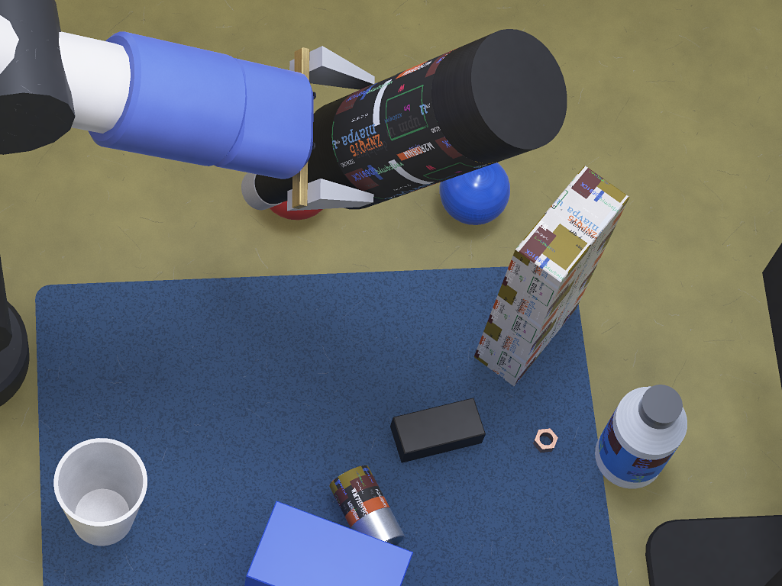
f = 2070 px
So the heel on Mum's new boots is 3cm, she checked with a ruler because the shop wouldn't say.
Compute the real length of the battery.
6cm
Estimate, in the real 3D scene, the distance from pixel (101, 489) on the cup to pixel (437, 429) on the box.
26cm
